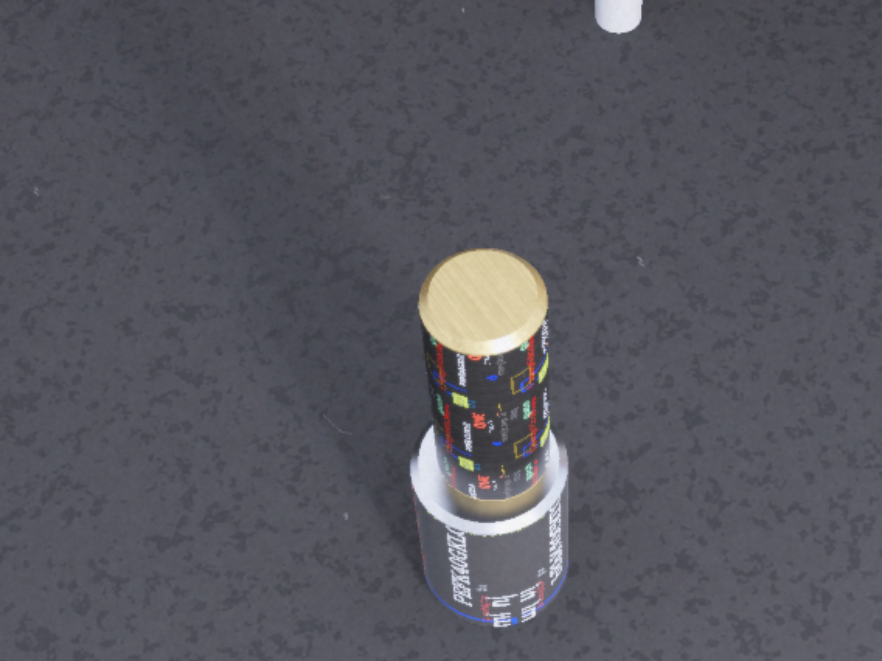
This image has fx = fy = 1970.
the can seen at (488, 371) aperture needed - 0.051 m
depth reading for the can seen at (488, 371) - 0.807 m
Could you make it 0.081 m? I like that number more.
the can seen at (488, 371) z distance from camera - 0.807 m
